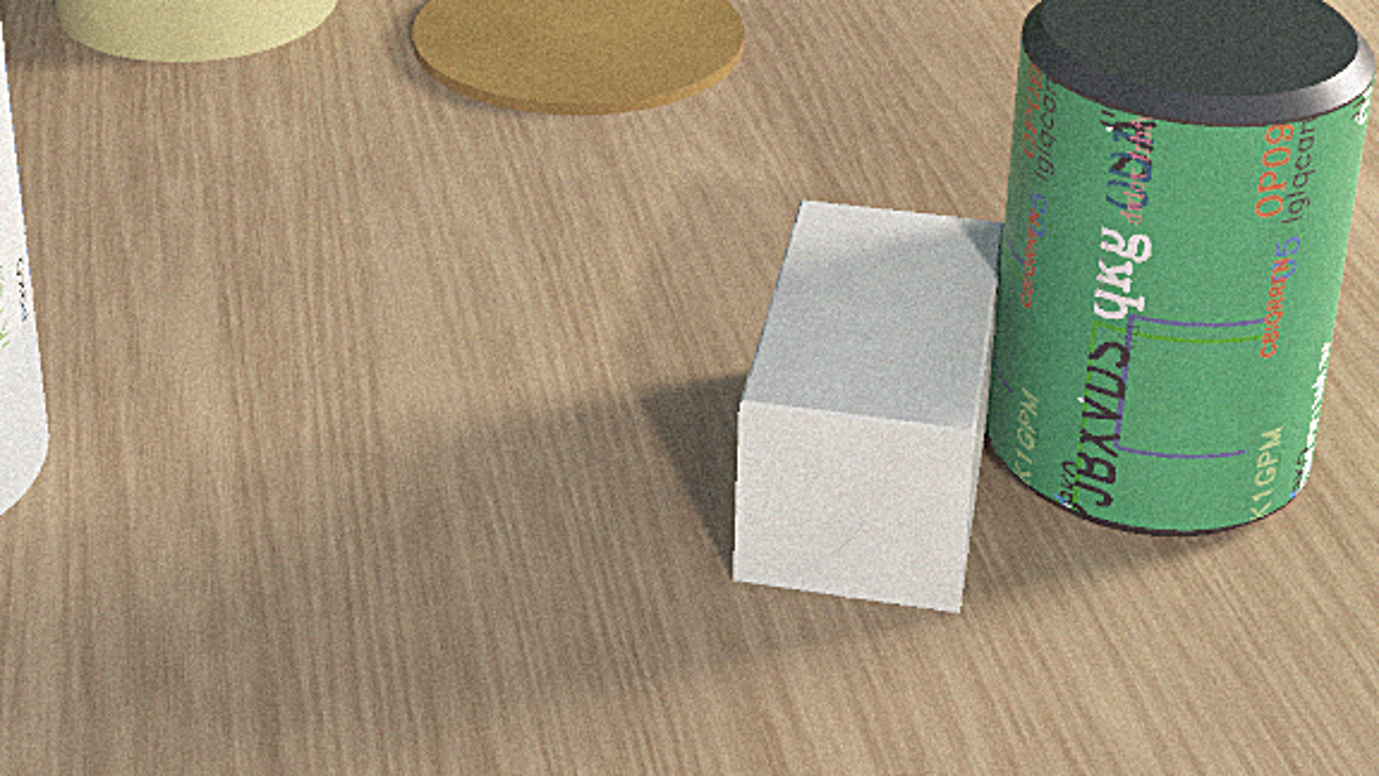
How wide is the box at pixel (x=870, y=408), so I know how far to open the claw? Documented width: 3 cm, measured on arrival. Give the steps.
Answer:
True size = 3.0 cm, as given
No estimate is needed, so the answer is 3.0 cm.
